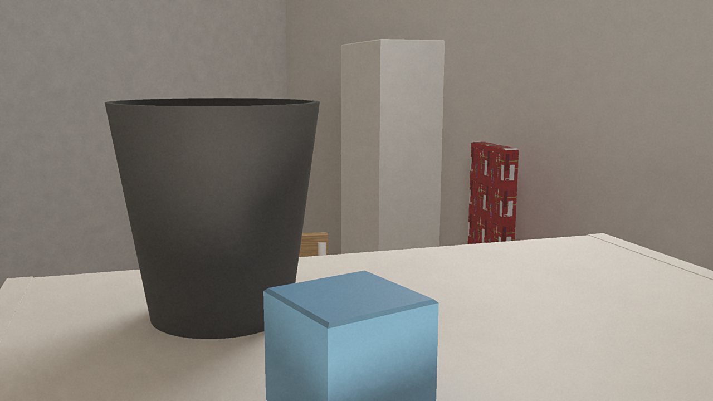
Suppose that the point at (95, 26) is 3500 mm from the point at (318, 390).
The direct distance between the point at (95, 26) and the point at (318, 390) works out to 3500 mm.
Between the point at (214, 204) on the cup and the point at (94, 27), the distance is 3404 mm.
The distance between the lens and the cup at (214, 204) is 277 mm.
